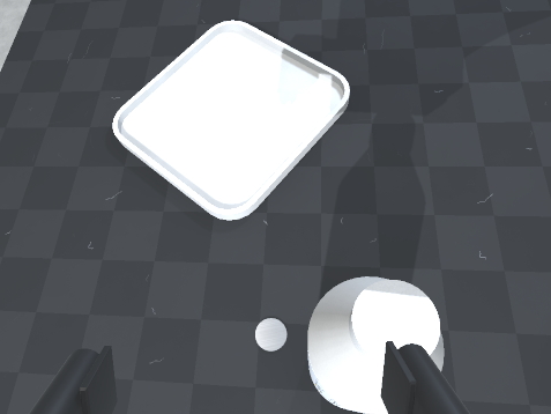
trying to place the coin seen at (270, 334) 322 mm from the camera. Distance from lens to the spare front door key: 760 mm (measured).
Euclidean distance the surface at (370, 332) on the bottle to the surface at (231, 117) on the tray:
297 mm
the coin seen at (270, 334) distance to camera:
306 mm
